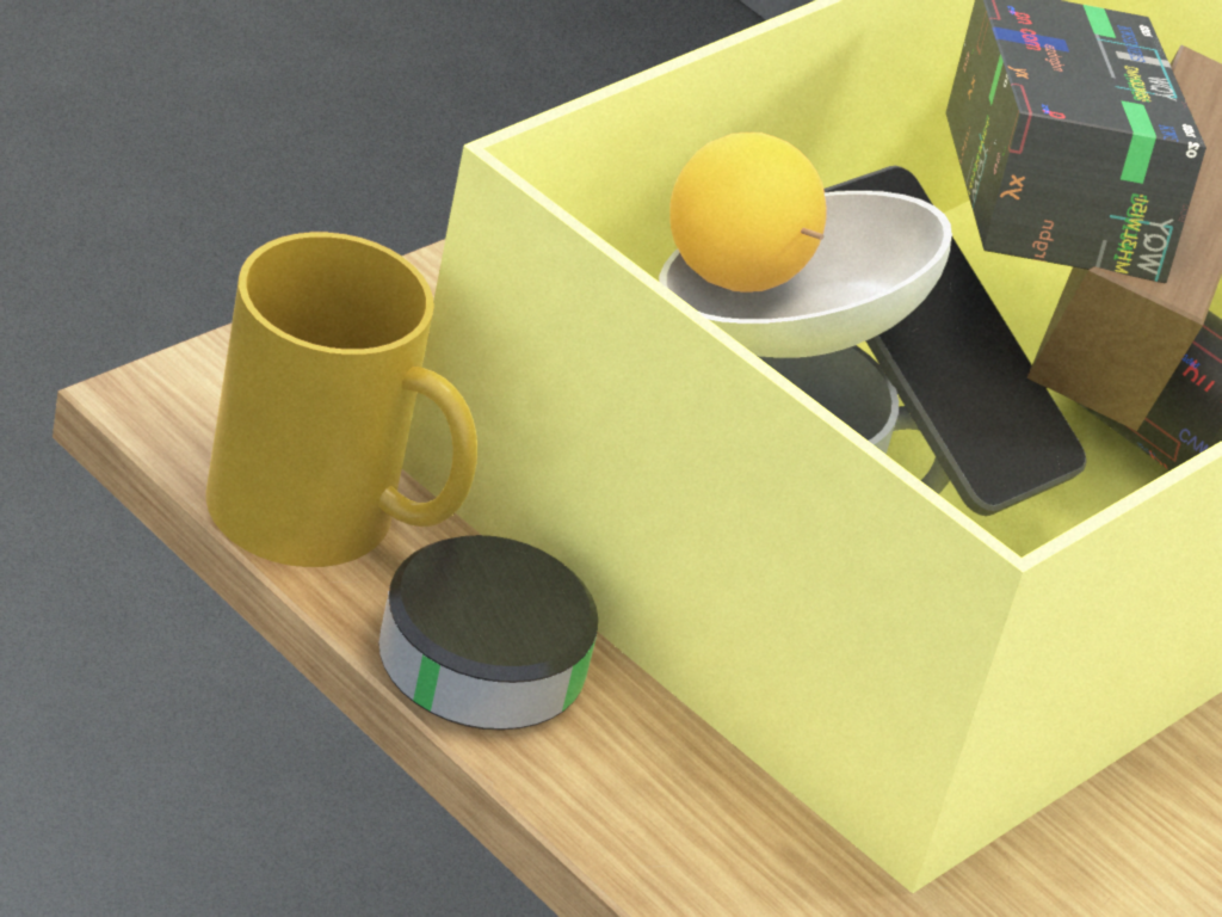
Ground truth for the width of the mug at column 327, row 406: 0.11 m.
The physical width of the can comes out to 0.09 m.
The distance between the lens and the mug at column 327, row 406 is 1.55 m.
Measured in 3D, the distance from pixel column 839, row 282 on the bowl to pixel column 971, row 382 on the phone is 0.08 m.
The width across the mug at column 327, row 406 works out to 0.11 m.
